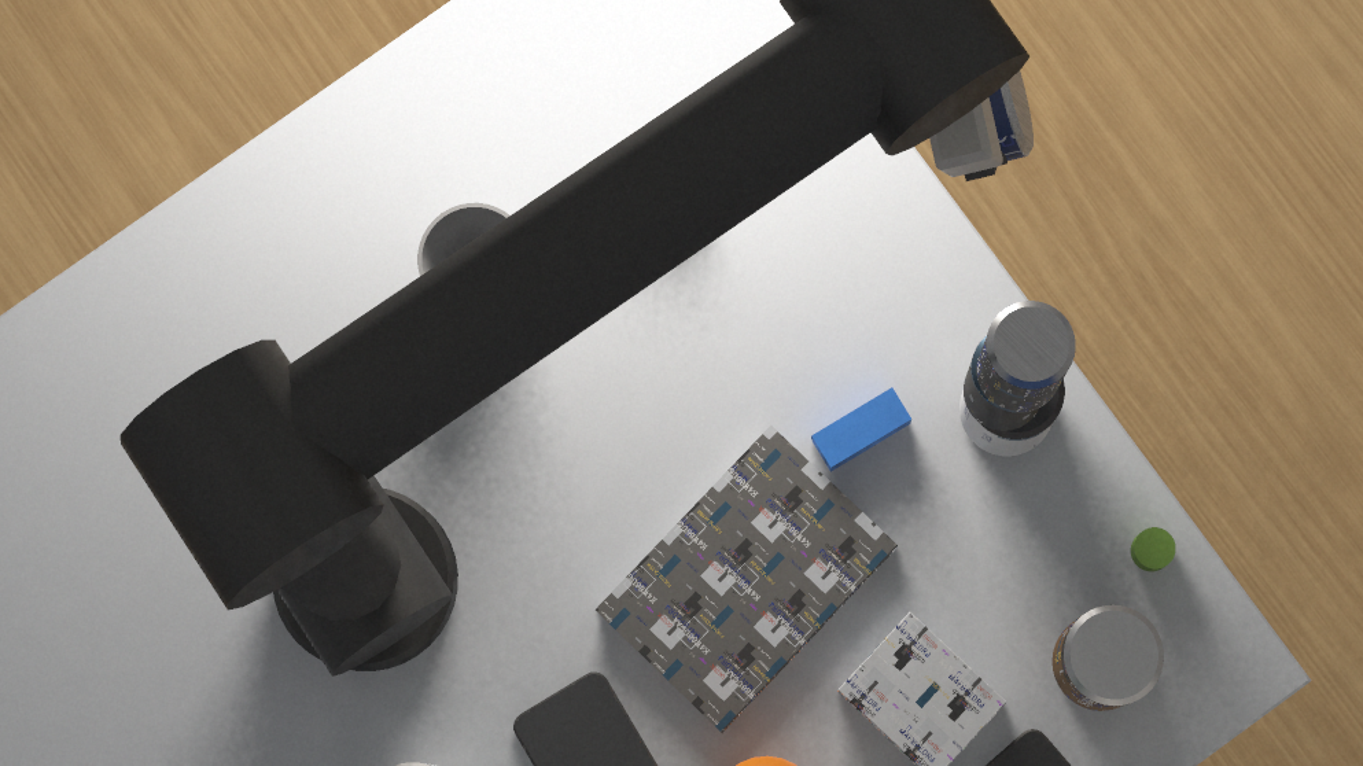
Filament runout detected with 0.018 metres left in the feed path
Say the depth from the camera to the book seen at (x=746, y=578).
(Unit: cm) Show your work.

Actual span ≈ 17.6 cm
Opposite edges: (658, 671), (835, 486)
Apparent span = √((835 − 658)² + (671 − 486)²) = 256 px
Focal length ≈ 3500 px
Distance = focal length × actual span ÷ apparent span = 3500 × 17.6 ÷ 256 = 240.6 cm
